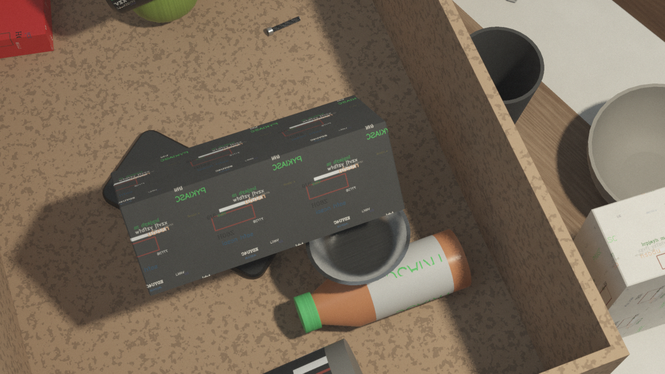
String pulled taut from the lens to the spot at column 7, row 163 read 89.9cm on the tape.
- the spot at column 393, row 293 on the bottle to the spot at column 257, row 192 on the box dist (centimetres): 14.6
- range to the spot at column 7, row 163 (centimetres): 89.9
